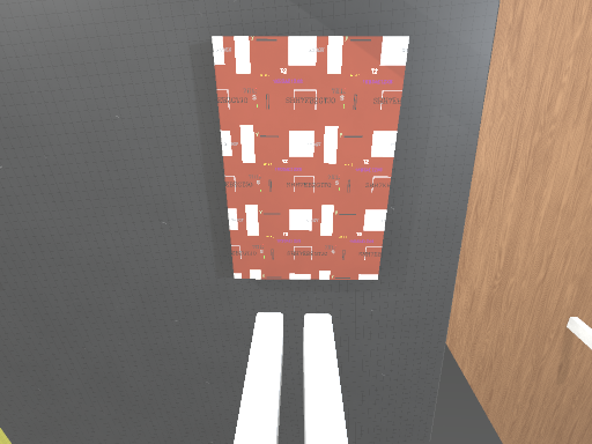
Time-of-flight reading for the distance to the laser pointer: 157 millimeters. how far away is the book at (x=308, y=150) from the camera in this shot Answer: 302 millimeters.
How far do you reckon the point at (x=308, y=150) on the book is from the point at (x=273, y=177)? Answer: 44 millimeters.
